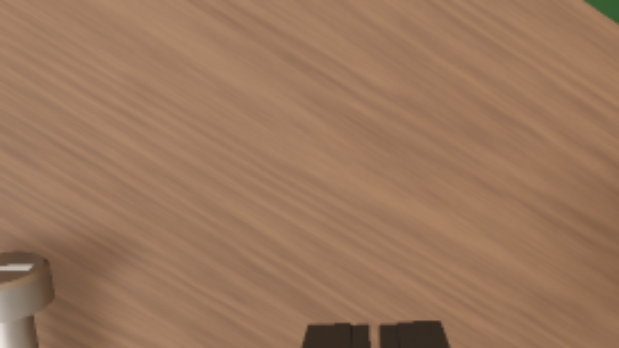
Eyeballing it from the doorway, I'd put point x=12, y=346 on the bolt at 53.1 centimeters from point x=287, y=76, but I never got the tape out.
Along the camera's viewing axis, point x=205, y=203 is 13.5 centimeters out.
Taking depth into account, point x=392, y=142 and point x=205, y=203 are 3.1 centimeters apart.
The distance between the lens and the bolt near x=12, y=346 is 13.3 centimeters.
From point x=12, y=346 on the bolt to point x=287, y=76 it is 6 centimeters.
